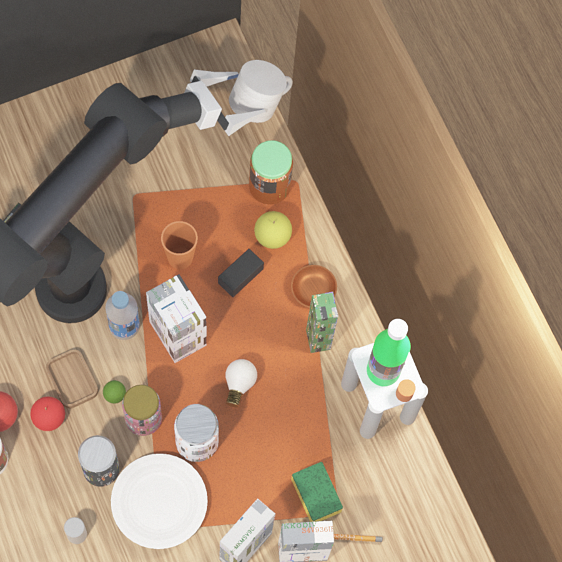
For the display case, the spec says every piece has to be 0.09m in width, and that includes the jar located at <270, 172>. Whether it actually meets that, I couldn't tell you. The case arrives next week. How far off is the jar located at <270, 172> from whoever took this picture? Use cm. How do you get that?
True size ≈ 7.9 cm
Edges: (249, 170), (292, 174)
Apparent size = √((292 - 249)² + (174 - 170)²) = 43 px
Focal length ≈ 1600 px
Depth = focal length × true size / apparent size = 1600 × 7.9 / 43 = 294.0 cm
